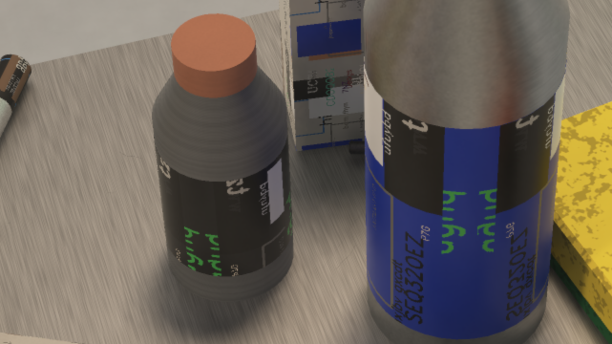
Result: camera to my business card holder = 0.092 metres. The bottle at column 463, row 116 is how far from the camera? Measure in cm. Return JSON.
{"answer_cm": 68.8}
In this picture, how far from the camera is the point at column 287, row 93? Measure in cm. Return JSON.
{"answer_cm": 86.6}
